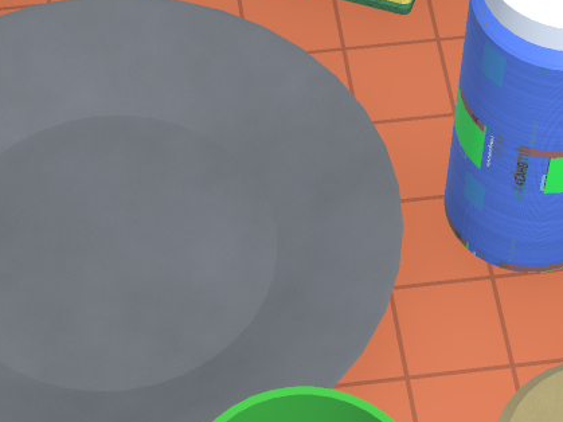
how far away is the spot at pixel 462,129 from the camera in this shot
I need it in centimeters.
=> Approx. 68.4 cm
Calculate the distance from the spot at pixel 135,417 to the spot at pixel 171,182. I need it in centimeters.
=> Approx. 11.2 cm
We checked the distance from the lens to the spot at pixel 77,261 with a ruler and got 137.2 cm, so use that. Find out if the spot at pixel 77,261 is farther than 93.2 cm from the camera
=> Yes
